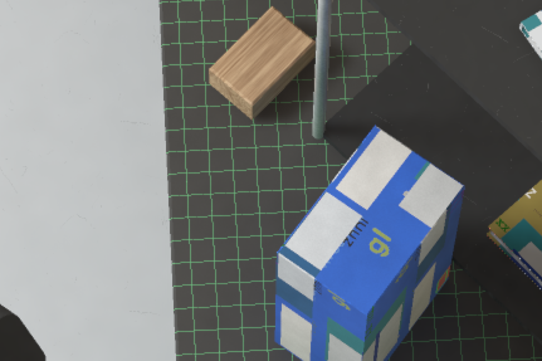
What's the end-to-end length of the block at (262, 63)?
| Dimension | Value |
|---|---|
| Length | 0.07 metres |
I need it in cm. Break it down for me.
Actual span ~ 7.0 cm (given)
No estimate is needed, so the answer is 7.0 cm.
